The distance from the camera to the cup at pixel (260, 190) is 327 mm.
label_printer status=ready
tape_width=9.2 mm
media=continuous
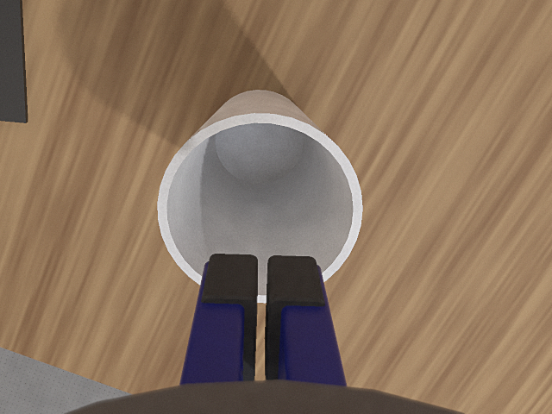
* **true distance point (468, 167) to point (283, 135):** 108 mm
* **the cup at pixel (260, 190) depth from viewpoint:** 327 mm
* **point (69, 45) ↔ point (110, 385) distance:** 219 mm
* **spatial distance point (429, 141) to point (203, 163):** 129 mm
